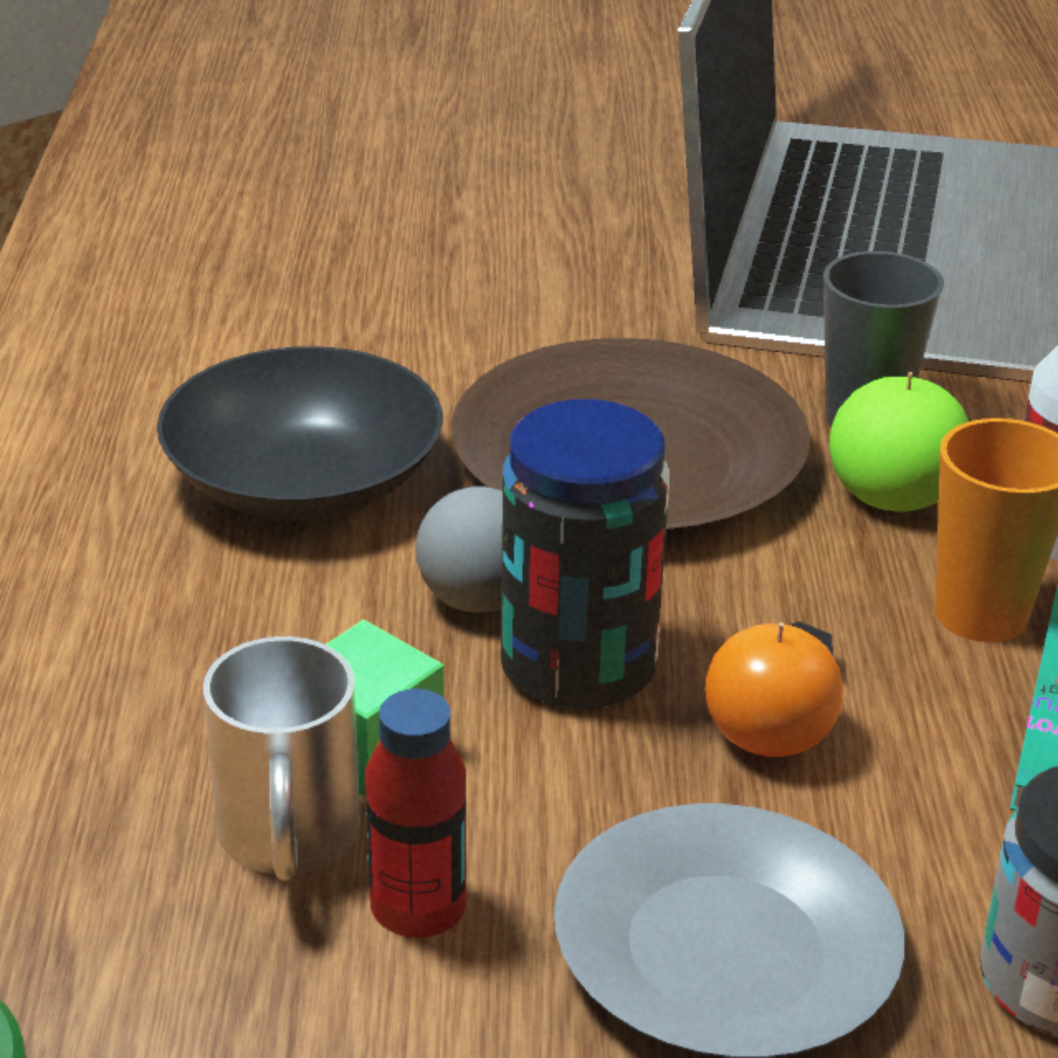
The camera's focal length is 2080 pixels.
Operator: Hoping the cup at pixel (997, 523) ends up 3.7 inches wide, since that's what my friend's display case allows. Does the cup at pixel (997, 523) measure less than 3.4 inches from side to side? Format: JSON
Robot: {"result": true}
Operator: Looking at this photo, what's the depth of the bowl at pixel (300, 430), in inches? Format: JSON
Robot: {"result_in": 49.4}
